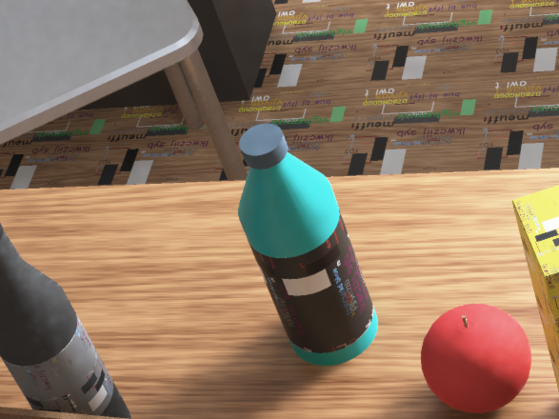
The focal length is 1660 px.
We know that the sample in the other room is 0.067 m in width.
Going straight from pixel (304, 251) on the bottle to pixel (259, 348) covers 0.141 m.
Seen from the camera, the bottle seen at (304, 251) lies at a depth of 1.129 m.
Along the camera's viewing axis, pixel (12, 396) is 1.277 m out.
